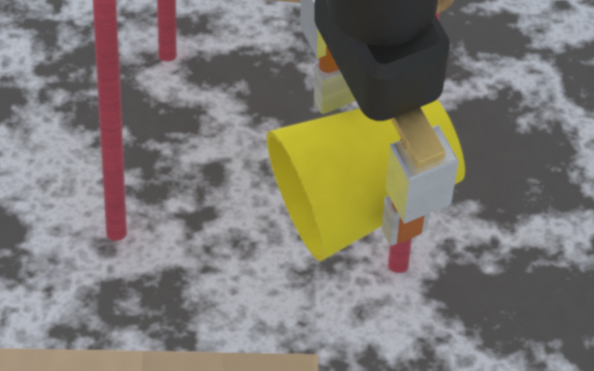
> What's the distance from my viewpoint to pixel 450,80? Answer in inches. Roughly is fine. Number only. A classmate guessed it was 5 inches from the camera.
97
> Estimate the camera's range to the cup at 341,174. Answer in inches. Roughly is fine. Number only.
29
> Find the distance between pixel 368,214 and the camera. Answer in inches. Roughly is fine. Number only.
30
